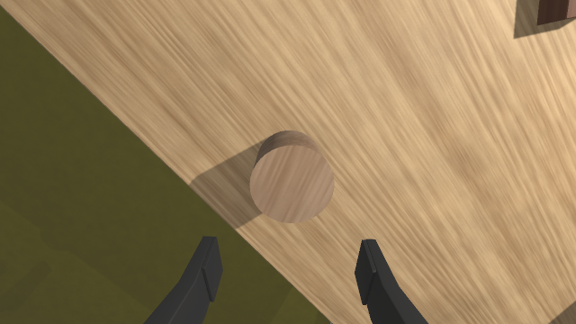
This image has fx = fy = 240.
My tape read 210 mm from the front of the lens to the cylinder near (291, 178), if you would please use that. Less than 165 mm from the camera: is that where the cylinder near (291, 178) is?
no

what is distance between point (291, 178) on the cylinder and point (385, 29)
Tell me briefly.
Straight line: 177 mm.

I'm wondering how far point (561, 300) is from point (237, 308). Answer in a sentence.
It comes to 2054 mm.

